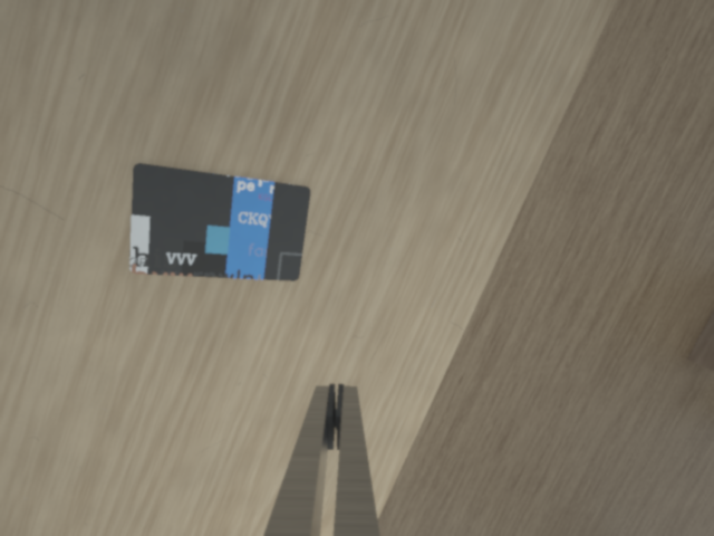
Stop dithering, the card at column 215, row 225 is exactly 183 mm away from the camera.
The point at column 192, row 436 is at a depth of 208 mm.
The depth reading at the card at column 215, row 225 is 183 mm.
